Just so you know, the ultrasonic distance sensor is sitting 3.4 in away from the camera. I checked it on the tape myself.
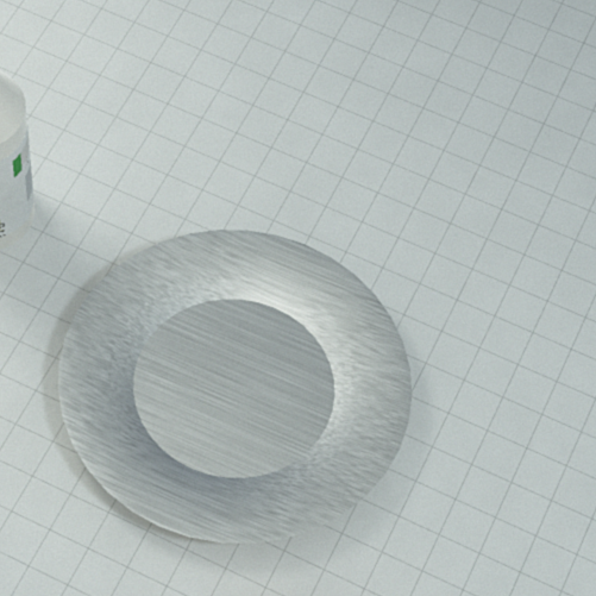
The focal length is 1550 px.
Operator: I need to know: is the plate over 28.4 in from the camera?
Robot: yes
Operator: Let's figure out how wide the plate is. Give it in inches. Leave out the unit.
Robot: 9.5
